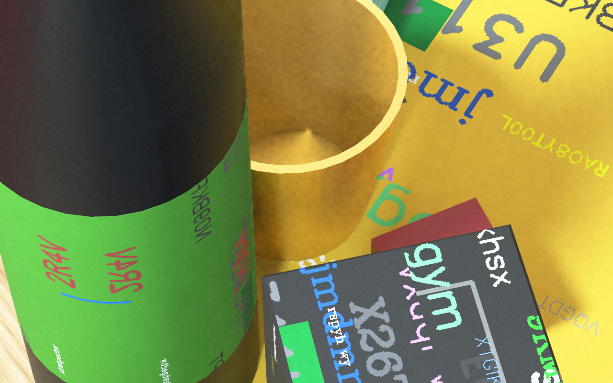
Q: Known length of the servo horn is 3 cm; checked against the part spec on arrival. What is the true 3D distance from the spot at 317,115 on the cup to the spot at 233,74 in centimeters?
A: 19
